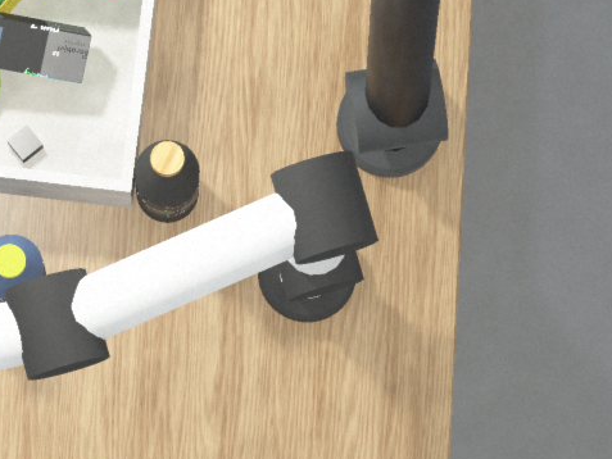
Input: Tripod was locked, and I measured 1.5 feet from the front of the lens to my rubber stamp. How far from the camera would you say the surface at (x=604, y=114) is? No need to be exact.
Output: 16 feet.
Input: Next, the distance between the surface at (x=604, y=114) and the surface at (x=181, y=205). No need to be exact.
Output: 3 feet or so.
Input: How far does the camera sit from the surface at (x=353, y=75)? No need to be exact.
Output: That's 12 feet.
